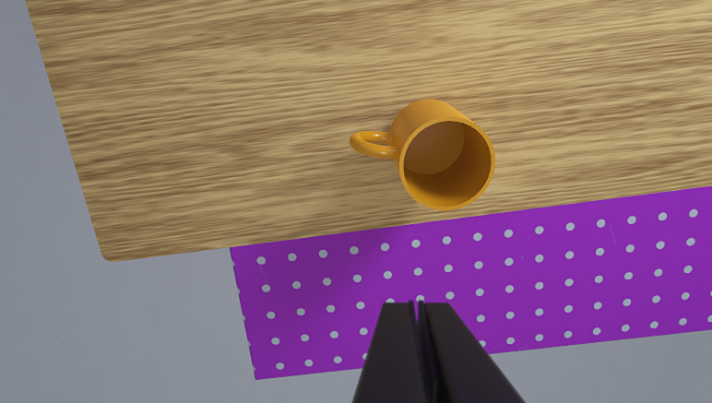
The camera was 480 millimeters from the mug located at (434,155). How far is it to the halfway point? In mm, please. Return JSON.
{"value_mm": 240}
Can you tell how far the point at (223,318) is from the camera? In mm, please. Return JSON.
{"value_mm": 1393}
